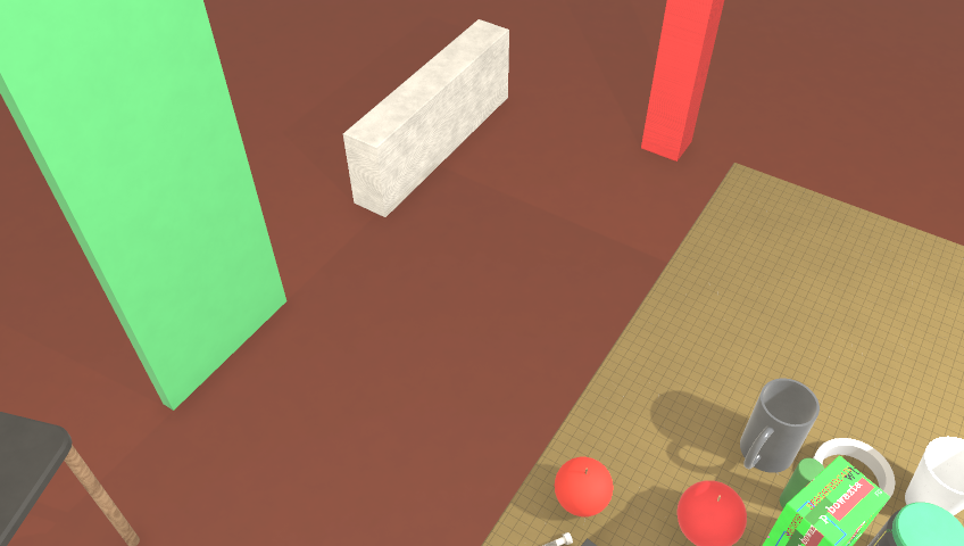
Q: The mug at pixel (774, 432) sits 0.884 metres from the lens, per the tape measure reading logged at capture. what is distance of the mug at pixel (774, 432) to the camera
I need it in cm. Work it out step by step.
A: Distance from the camera ≈ 88.4 cm (your figure)
Answer: 88.4 cm
